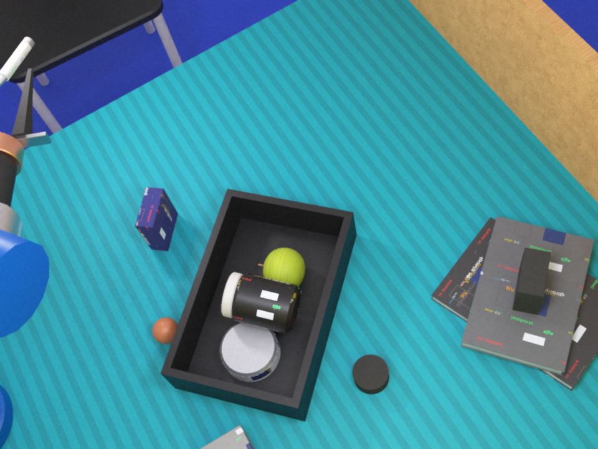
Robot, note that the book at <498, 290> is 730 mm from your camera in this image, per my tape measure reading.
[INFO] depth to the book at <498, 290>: 730 mm
